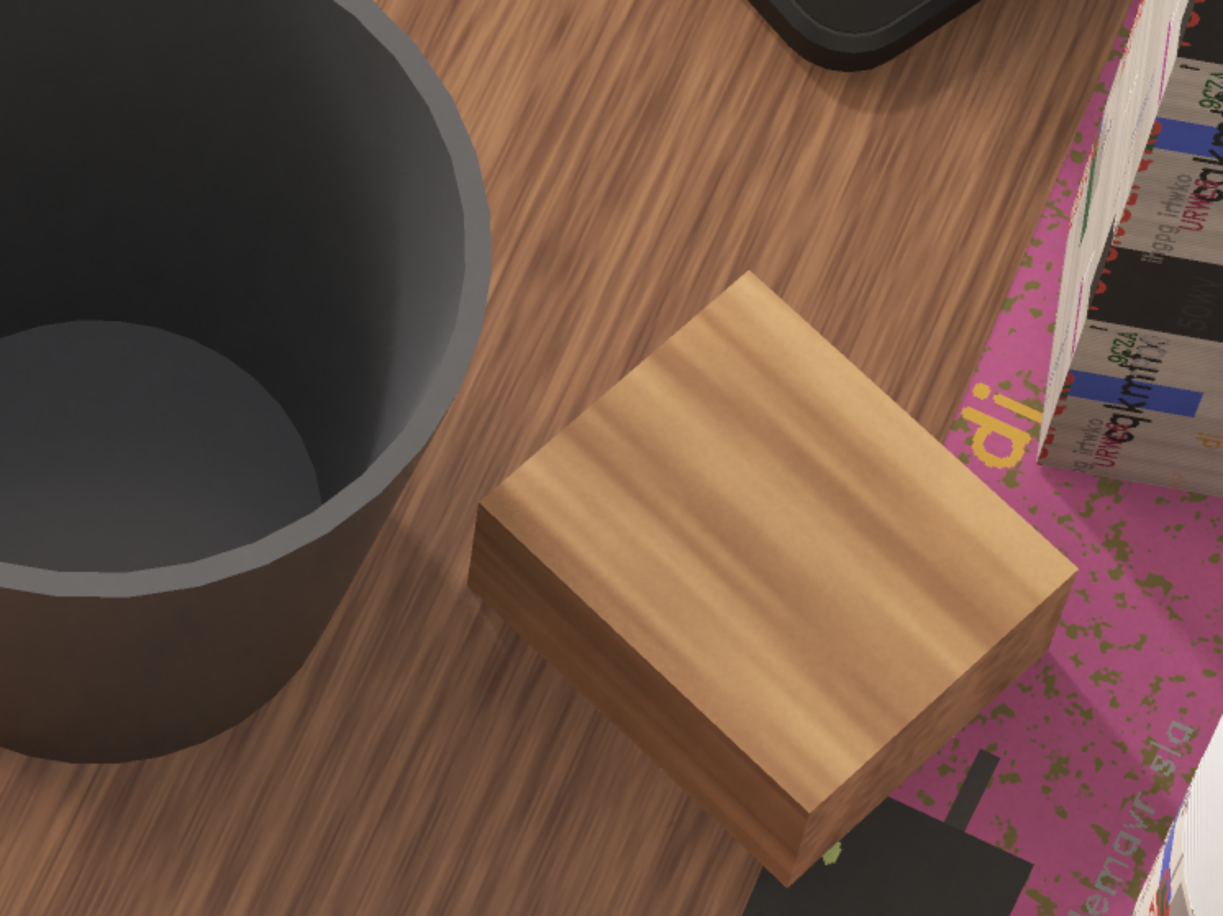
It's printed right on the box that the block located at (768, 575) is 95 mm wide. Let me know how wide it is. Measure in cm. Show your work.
True span = 9.5 cm, as given
Answer: 9.5 cm
